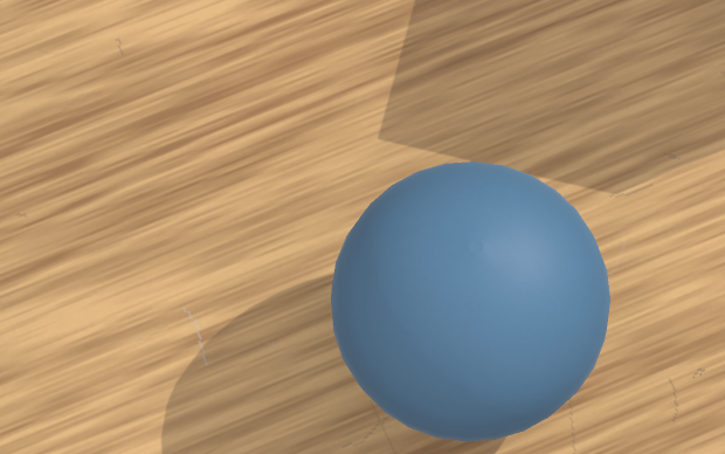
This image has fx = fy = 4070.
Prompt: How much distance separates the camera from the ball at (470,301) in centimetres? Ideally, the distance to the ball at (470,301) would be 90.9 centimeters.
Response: 60.3

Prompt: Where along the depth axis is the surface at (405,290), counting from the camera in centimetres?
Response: 60.6

